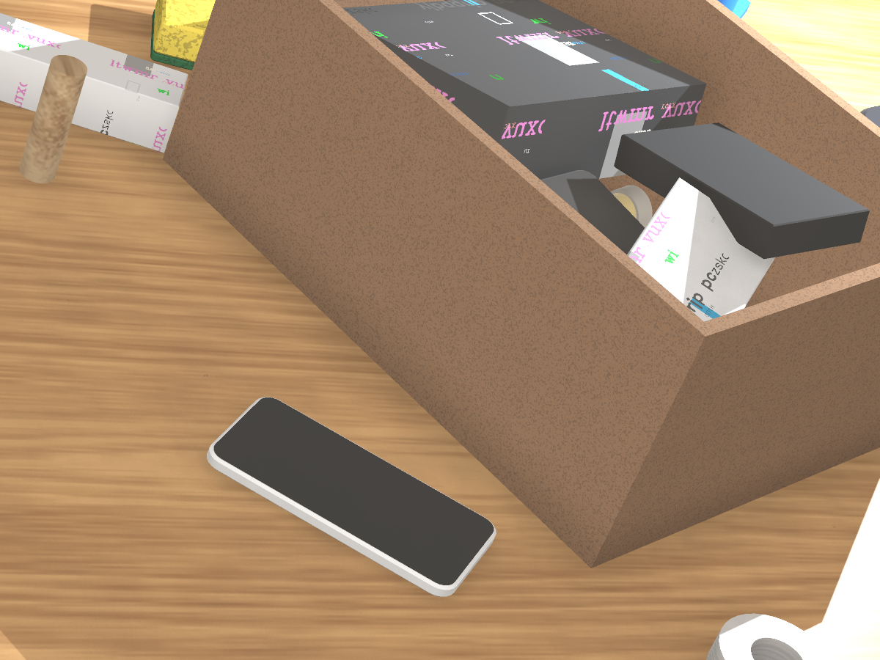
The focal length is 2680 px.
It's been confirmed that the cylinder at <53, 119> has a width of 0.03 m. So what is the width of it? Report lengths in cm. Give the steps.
Actual size ≈ 3.0 cm, as given
No estimate is needed, so the answer is 3.0 cm.
